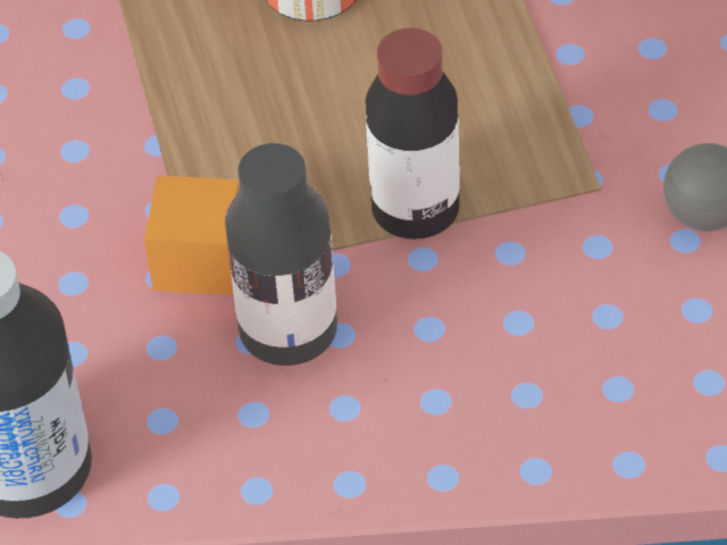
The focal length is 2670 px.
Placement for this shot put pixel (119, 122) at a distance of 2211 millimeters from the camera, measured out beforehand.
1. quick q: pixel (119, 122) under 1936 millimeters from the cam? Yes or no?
no
